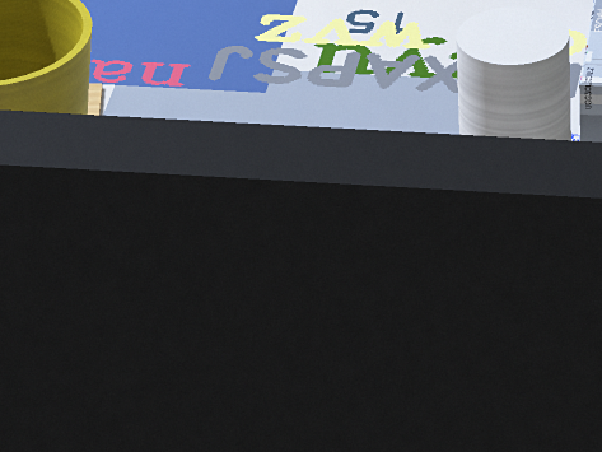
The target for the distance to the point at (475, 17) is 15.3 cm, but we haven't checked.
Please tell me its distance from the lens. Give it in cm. 160.7 cm
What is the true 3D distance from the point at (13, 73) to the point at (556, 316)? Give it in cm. 73.2 cm
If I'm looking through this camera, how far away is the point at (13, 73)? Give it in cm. 160.8 cm
